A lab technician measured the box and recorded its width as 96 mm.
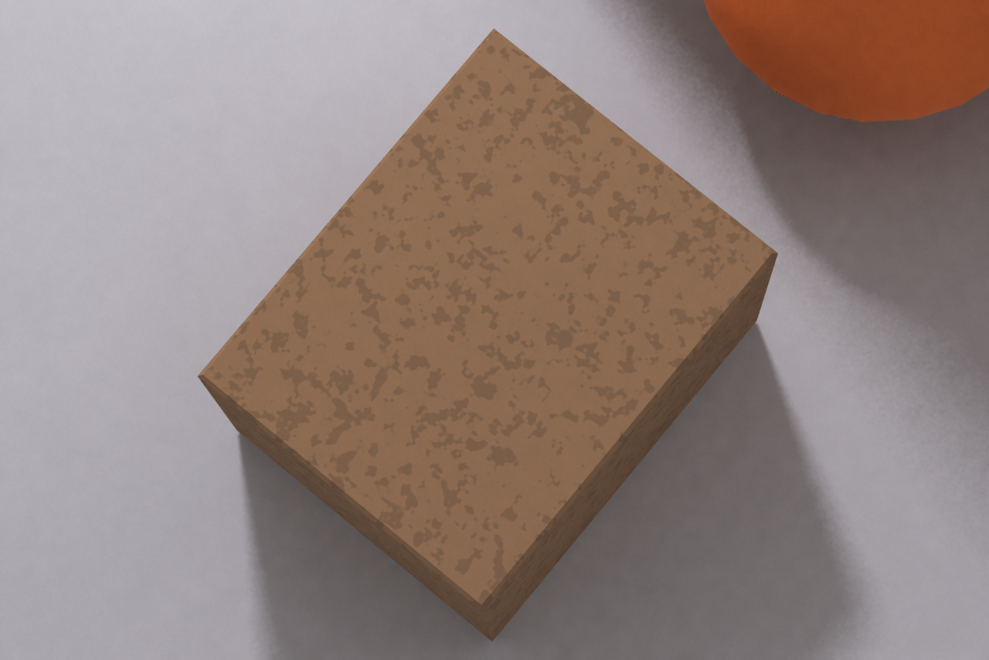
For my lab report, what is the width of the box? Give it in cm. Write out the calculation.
Actual size ≈ 9.6 cm (as stated)
There's nothing to calculate: the width is 9.6 cm.
